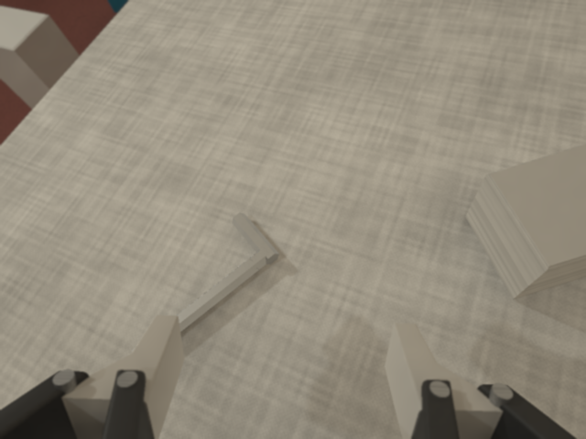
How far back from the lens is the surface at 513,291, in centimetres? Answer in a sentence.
The surface at 513,291 has a depth from the camera of 17.6 cm.

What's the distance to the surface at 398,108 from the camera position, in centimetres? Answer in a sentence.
The range from the camera to the surface at 398,108 is 24.2 cm.

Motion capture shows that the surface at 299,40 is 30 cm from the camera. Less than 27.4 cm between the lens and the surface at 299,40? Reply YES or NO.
NO

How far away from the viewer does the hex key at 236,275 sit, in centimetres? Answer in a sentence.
The camera is separated from the hex key at 236,275 by 20.9 cm.

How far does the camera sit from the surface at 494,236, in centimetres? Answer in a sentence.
The z-distance from the camera to the surface at 494,236 is 18.7 cm.

